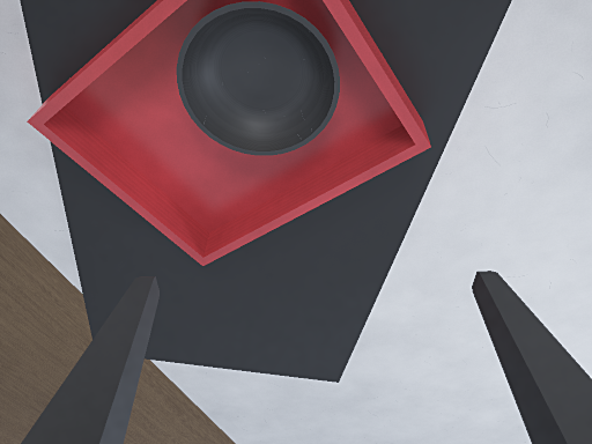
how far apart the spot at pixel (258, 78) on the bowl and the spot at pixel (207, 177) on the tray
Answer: Roughly 8.4 centimetres
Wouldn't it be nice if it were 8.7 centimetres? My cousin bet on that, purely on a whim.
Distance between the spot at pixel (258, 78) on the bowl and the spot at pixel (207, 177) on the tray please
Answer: Roughly 8.4 centimetres
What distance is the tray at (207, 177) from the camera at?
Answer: Roughly 32.1 centimetres
